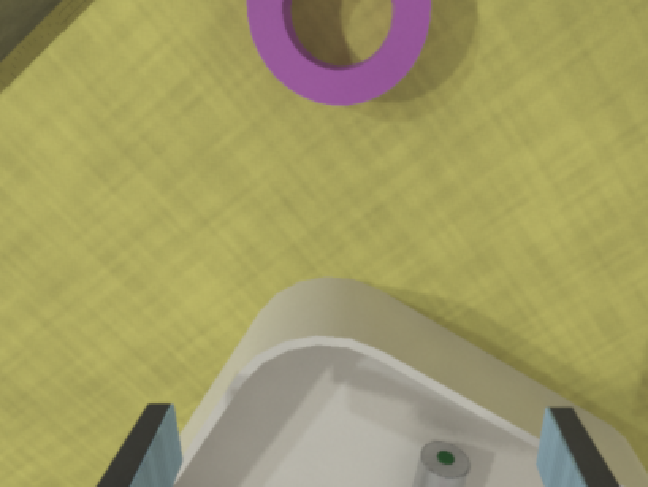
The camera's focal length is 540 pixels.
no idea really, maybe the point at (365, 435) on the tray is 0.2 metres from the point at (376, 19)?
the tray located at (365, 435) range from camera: 0.23 metres
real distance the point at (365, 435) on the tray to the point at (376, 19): 0.164 metres
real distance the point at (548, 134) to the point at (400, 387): 0.114 metres
